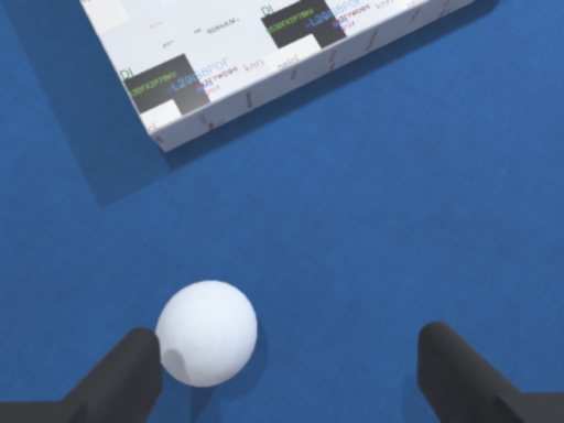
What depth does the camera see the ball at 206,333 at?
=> 11.1 cm.
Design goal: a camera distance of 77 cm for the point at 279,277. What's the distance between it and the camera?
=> 15.3 cm.
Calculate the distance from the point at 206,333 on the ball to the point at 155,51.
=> 12.3 cm.
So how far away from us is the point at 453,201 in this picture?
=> 16.3 cm.
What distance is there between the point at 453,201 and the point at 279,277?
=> 9.8 cm.
